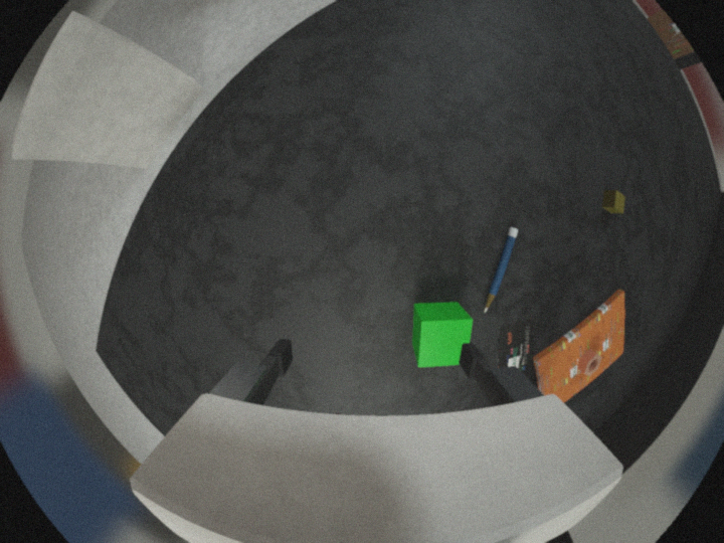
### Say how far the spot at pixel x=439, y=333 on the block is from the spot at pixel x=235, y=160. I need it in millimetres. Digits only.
311

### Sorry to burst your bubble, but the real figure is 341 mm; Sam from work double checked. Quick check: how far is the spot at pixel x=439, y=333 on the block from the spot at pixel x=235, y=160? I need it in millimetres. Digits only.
341

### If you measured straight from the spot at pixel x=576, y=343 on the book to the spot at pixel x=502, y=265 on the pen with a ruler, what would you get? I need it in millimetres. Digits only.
227

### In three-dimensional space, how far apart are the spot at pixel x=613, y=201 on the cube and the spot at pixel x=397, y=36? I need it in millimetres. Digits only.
411

